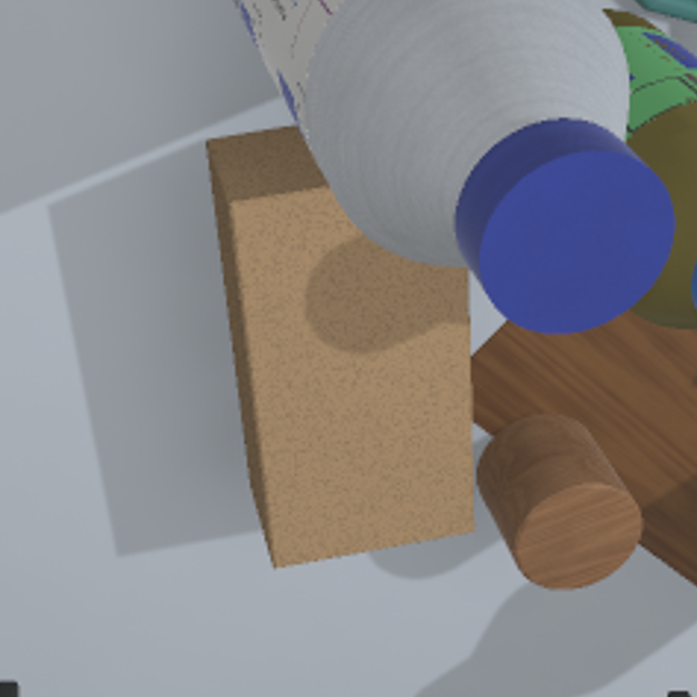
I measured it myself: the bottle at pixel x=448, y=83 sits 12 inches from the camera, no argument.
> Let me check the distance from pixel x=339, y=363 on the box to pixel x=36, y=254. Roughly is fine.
5 inches
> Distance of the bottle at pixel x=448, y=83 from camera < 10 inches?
no
